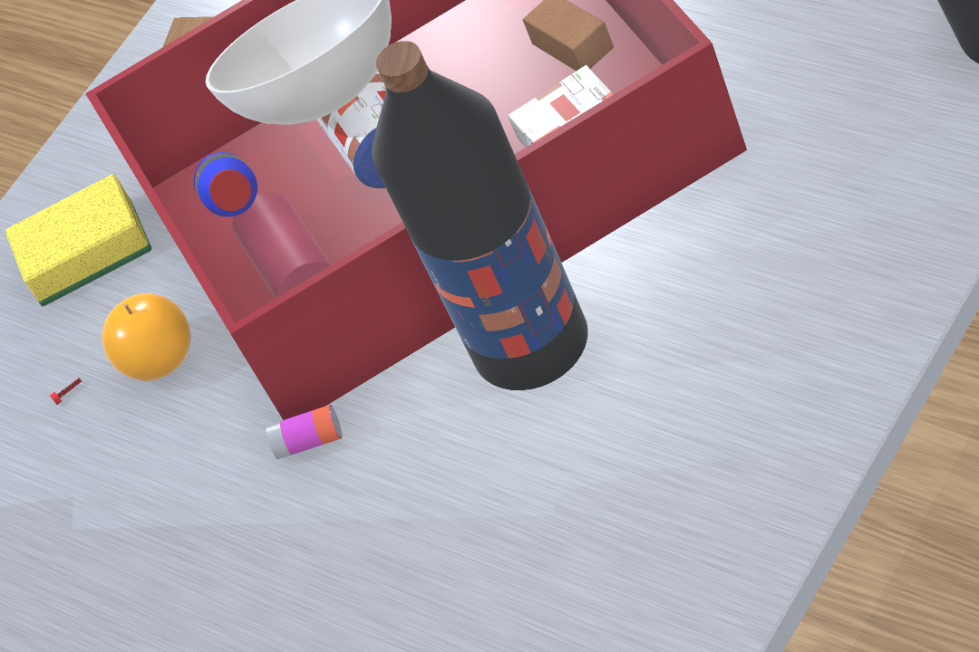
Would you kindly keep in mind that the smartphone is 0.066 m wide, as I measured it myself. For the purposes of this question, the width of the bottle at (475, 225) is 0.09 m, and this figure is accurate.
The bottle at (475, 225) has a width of 0.09 m.
